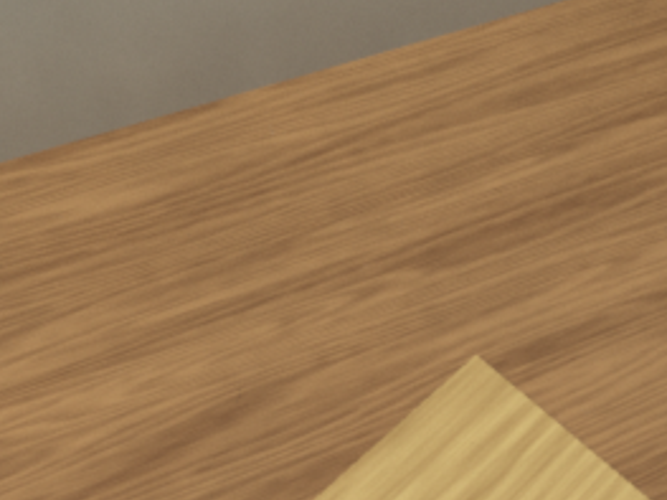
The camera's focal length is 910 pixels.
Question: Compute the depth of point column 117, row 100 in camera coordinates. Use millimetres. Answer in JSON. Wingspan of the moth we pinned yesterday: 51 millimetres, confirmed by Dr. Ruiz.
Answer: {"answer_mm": 619}

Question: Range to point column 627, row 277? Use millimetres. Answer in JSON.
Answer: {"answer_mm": 361}

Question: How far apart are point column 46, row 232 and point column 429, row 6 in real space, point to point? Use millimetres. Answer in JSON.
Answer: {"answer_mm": 366}

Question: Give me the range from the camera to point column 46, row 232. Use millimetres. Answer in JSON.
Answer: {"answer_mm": 387}

